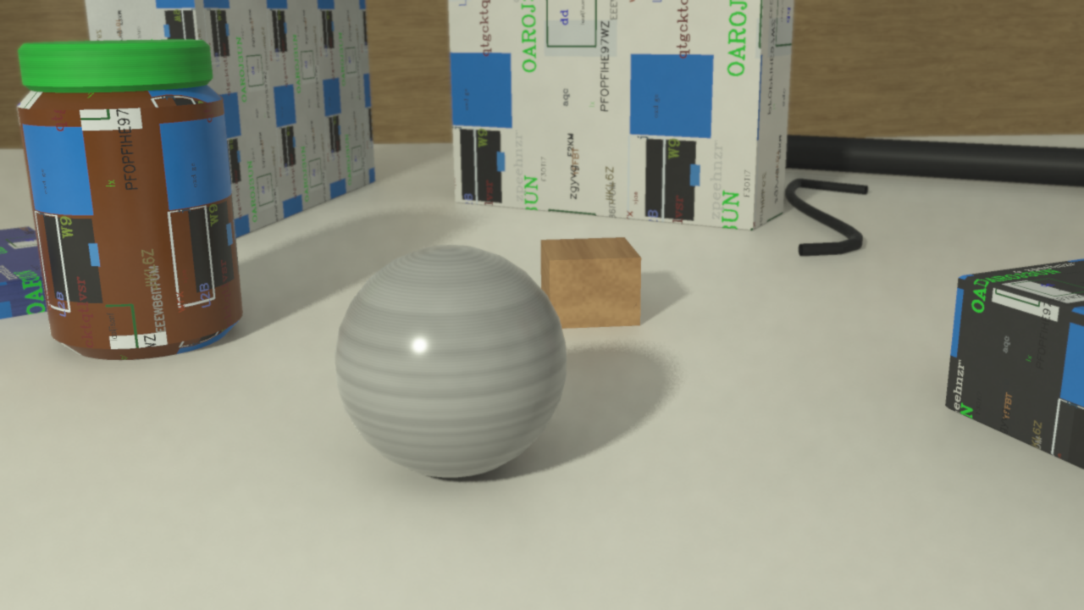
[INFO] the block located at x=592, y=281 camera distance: 38 centimetres
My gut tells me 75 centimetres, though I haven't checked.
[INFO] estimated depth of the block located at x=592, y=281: 38 centimetres
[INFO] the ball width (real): 5 centimetres
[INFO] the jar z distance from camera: 33 centimetres
